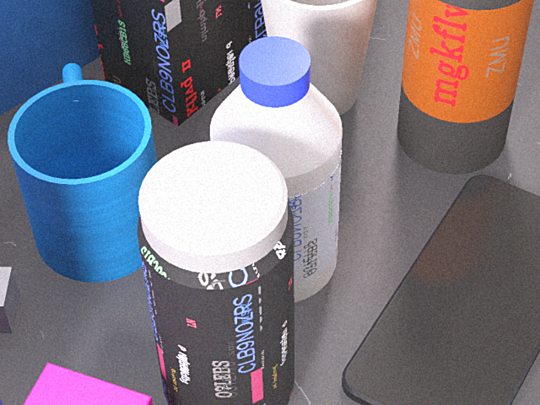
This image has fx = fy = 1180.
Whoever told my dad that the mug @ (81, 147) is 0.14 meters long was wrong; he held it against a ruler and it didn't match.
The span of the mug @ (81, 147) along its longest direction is 0.11 meters.
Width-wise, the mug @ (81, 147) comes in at 0.06 meters.
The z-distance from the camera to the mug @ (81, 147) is 0.6 meters.
